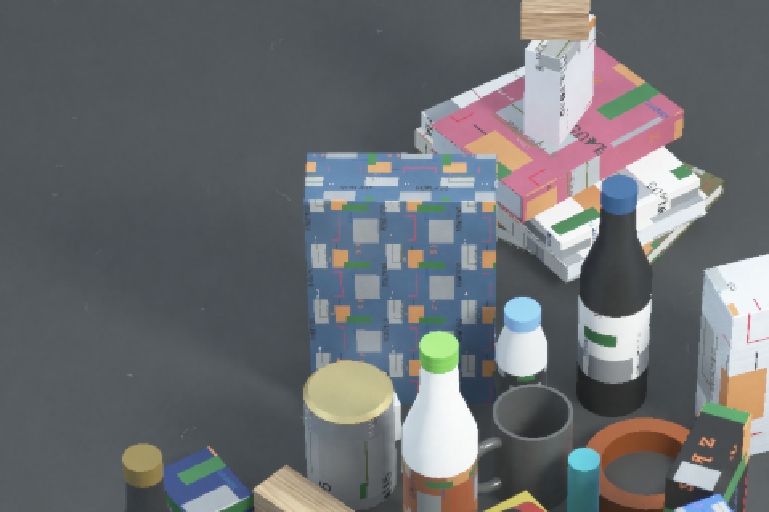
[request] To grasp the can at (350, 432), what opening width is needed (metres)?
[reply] 0.07 m
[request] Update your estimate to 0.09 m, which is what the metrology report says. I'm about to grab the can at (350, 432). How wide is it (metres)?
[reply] 0.09 m
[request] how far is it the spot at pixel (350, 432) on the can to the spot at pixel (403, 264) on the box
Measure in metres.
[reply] 0.19 m
